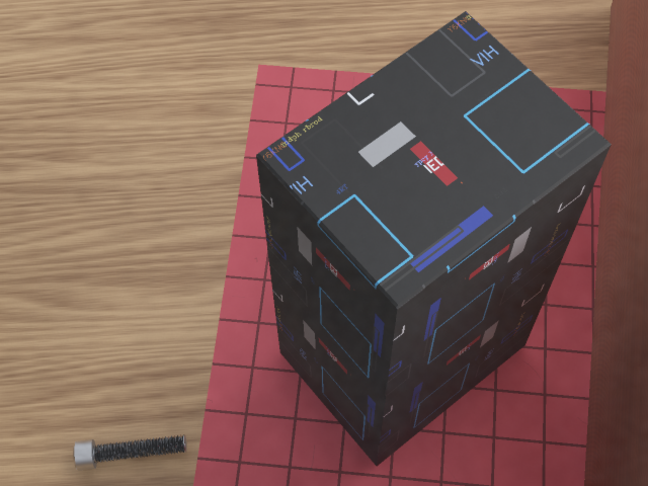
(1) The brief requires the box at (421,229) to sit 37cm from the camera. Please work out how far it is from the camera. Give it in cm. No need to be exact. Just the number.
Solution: 33
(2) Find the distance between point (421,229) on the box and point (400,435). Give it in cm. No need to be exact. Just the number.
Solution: 15
